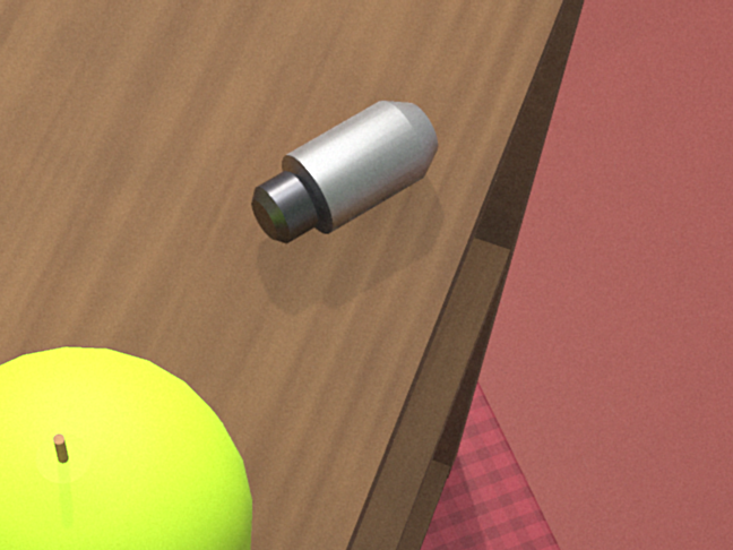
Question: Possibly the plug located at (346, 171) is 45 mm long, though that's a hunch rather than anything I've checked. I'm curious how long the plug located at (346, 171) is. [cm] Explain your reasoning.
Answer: Depth ~ 47.4 cm
Endpoints: (258, 223), (430, 122)
Apparent span = sqrt((430 - 258)**2 + (223 - 122)**2) = 199 px
Focal length ~ 1770 px
Real span = depth * apparent span / focal length = 47.4 * 199 / 1770 = 5.3 cm
